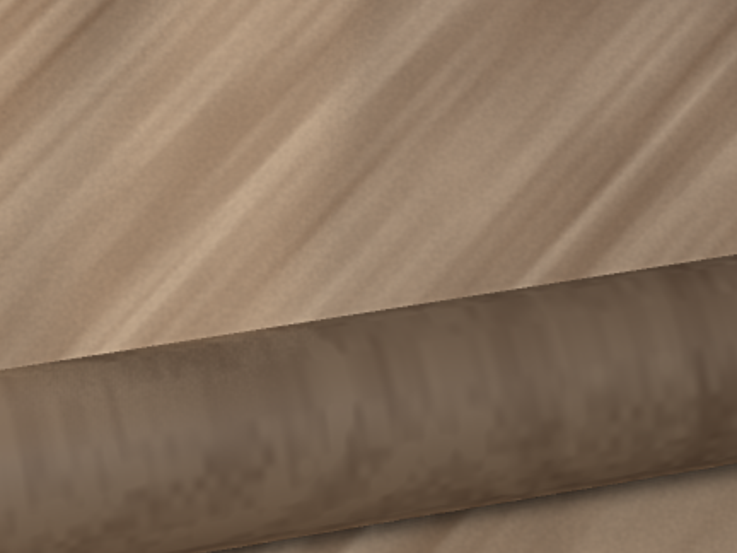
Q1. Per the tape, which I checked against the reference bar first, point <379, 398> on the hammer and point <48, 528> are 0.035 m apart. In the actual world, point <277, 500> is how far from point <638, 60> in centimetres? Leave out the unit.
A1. 7.8

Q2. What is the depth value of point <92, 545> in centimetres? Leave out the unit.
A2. 38.2

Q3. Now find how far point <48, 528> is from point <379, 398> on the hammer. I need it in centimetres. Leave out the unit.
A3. 3.5

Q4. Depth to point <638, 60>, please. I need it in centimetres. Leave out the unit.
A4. 43.3

